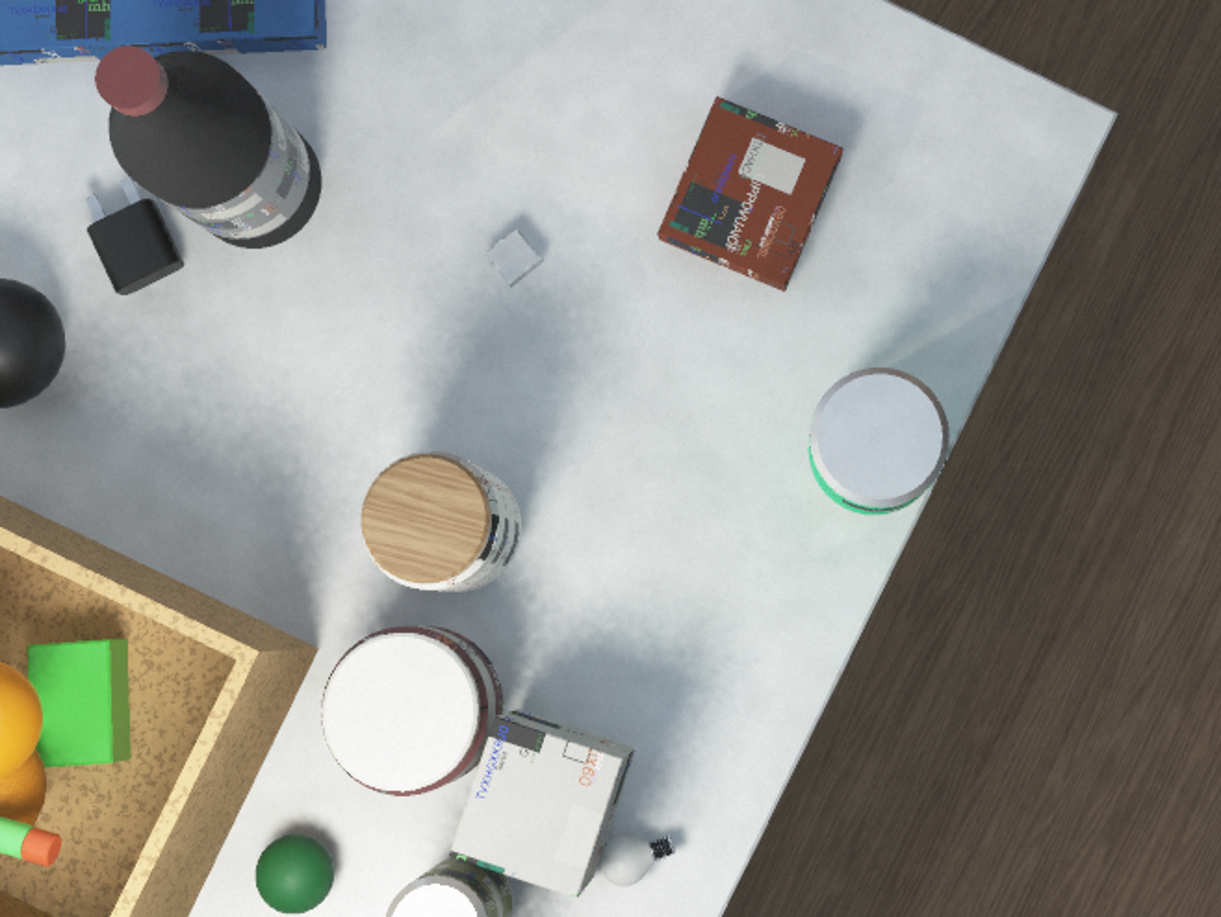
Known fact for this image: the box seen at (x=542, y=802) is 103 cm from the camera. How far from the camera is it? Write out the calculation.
Depth = 103.0 cm (as stated)
Answer: 103.0 cm
